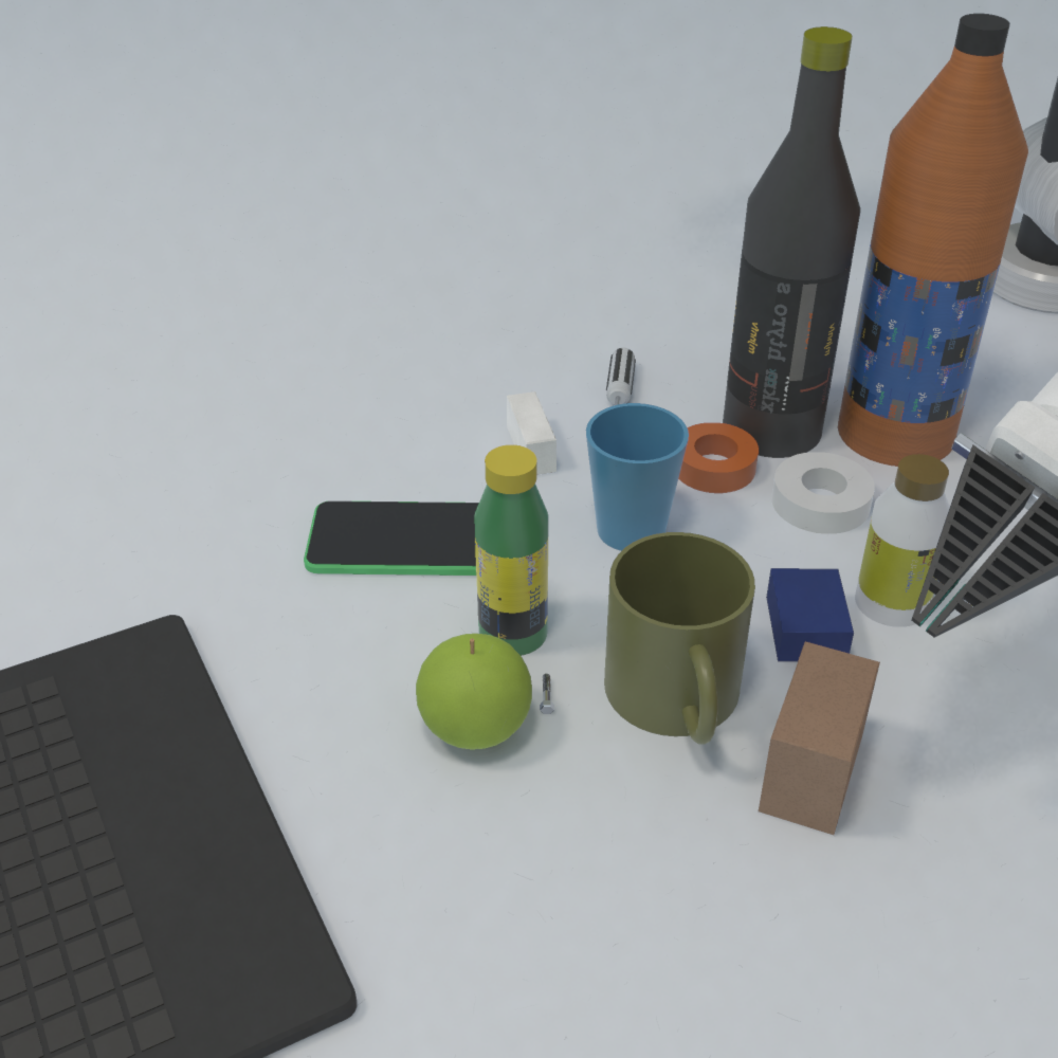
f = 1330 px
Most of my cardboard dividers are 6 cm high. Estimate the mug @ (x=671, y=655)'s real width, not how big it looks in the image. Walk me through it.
Distance ≈ 76.2 cm
Edges: (607, 625), (746, 646)
Apparent size = √((746 - 607)² + (646 - 625)²) = 141 px
Real size = distance × apparent size / focal length = 76.2 × 141 / 1330 = 8.1 cm
